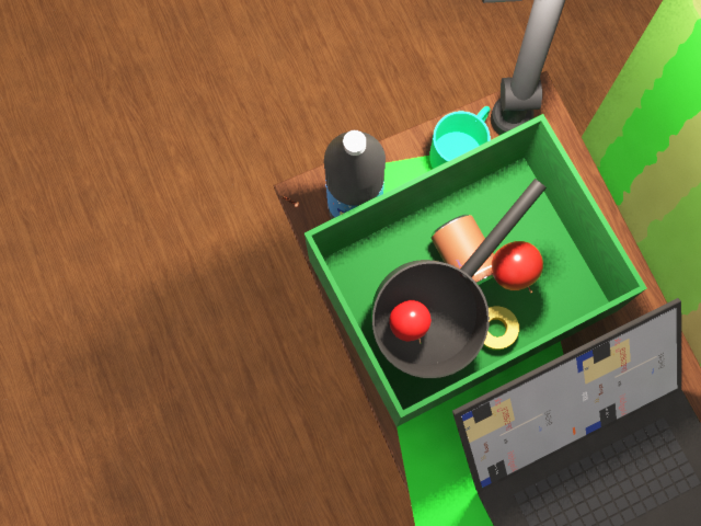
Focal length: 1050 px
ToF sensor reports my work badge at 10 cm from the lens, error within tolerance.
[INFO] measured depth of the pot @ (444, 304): 160 cm.
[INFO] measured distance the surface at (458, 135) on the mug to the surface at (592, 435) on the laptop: 53 cm.
